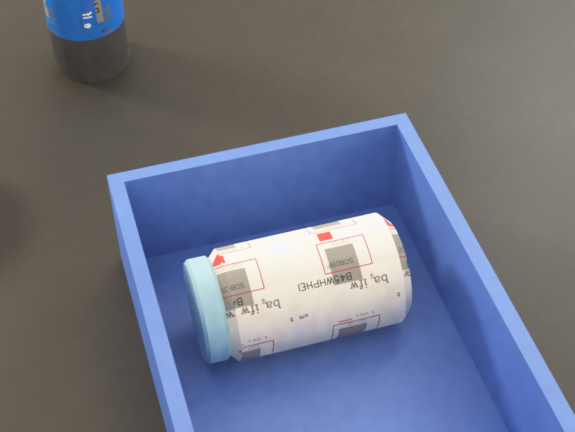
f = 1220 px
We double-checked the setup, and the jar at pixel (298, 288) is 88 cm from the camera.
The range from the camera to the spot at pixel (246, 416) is 89.3 cm.
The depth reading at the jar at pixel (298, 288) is 88 cm.
